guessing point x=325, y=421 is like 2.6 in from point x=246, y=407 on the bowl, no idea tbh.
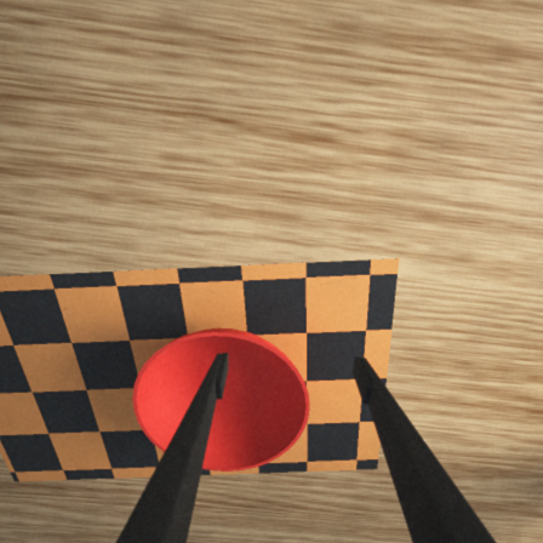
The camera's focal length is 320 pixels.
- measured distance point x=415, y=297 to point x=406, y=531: 12.1 in
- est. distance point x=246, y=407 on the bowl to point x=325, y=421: 3.2 in
